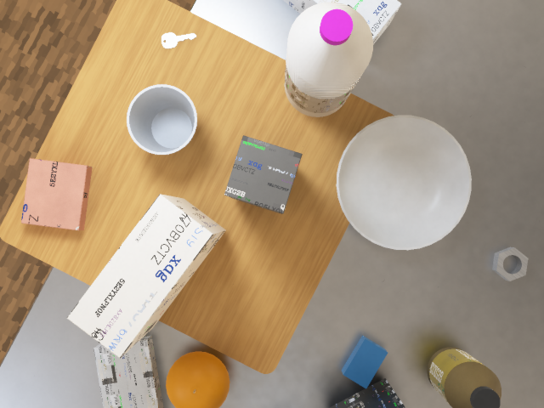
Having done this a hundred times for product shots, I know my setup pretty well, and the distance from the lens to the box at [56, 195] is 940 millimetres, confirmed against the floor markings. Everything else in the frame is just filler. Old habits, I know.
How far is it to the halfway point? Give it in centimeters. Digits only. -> 47
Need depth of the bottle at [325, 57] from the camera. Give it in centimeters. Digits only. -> 70.5
